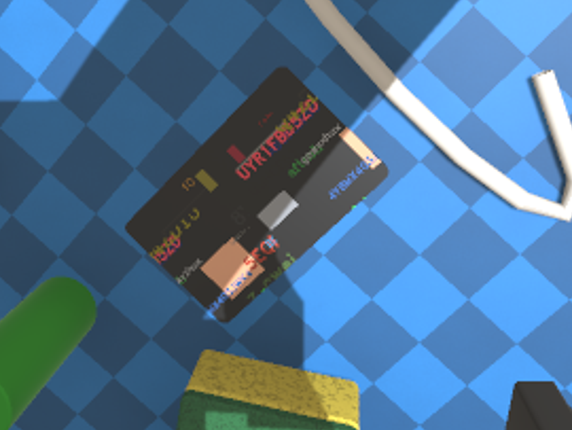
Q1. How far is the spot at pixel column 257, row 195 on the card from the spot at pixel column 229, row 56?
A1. 5.1 cm

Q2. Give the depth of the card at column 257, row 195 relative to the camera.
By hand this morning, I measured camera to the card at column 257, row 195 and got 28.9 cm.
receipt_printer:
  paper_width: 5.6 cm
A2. 28.9 cm

